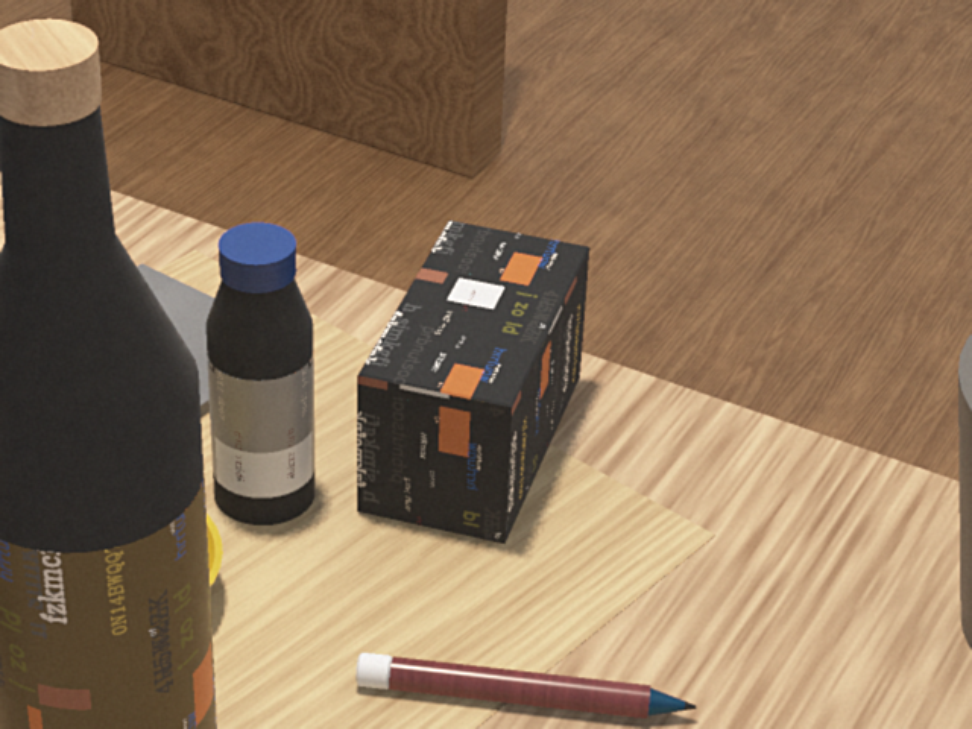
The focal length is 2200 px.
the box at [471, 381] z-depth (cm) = 87.2
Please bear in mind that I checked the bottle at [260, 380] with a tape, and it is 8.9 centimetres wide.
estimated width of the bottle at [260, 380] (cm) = 8.9
